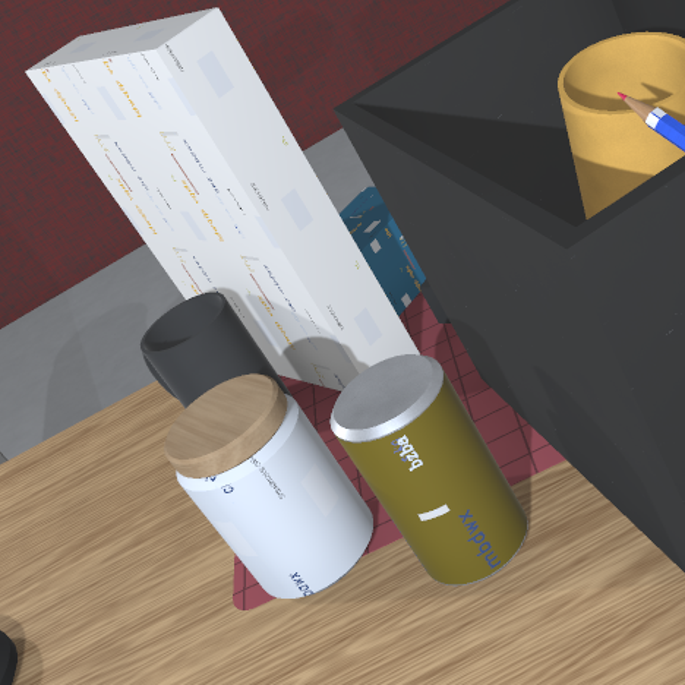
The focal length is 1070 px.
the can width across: 0.06 metres
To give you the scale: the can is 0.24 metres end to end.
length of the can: 0.24 metres
